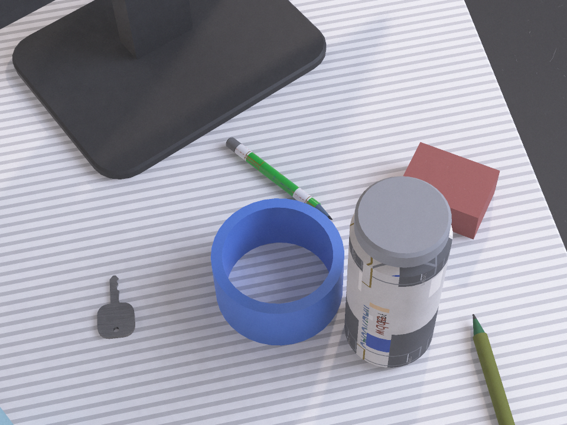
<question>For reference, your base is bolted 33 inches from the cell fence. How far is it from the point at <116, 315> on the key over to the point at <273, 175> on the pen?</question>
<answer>Around 6.3 inches, point to point.</answer>
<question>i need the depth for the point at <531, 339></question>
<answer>Approximately 30.5 inches.</answer>
